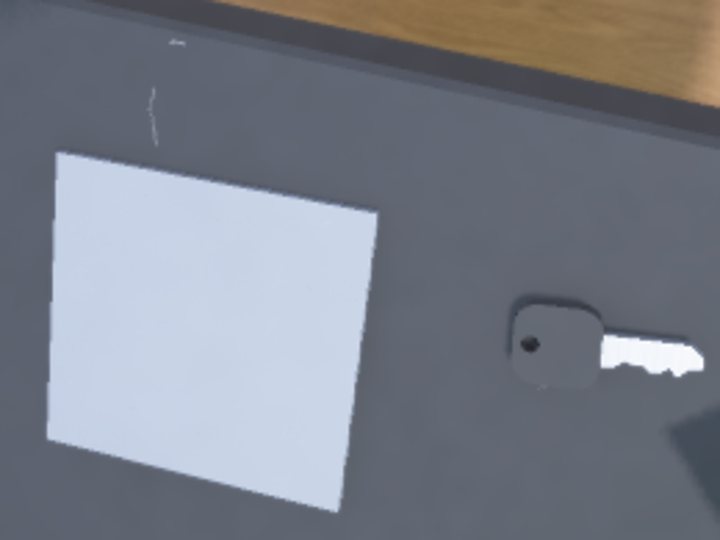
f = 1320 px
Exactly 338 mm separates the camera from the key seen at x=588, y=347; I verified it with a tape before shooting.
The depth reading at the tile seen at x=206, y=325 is 364 mm.
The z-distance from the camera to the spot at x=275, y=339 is 360 mm.
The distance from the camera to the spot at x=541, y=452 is 356 mm.
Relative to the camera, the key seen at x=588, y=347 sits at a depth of 338 mm.
